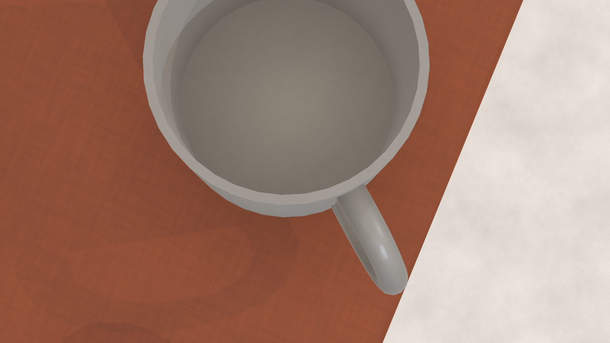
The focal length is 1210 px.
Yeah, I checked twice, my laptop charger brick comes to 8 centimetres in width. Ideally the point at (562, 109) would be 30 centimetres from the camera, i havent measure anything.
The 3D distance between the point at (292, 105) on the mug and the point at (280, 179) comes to 3 centimetres.
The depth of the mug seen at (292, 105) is 46 centimetres.
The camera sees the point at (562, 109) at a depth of 119 centimetres.
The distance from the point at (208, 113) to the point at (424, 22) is 9 centimetres.
